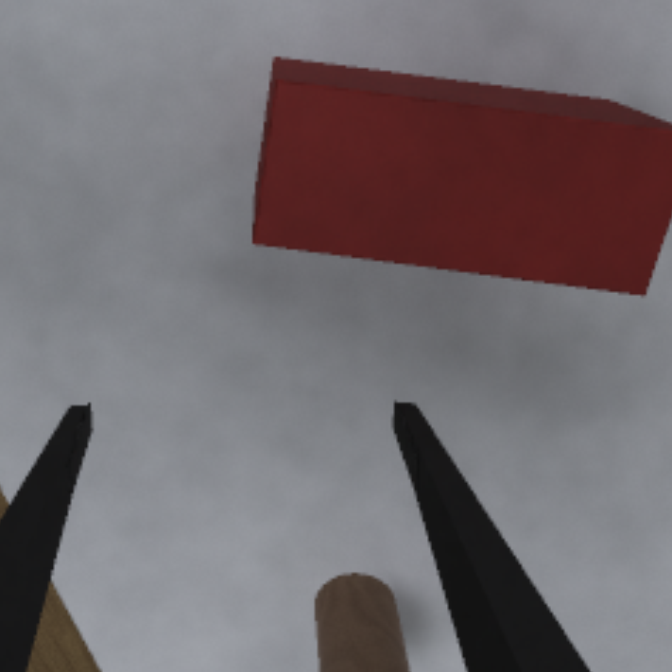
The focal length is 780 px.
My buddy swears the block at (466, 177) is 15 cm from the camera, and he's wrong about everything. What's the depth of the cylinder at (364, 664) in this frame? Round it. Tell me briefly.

Close to 27 cm.

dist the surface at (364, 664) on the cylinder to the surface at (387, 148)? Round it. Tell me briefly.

Around 18 cm.

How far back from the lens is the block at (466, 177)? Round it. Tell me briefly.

Its depth is about 19 cm.

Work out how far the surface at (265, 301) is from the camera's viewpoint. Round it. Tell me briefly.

Close to 26 cm.

